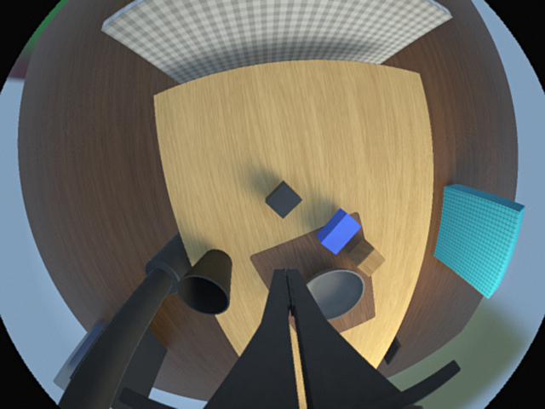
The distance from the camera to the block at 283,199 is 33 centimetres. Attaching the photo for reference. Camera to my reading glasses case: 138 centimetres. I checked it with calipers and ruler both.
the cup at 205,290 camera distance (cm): 35
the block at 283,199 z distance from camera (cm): 33
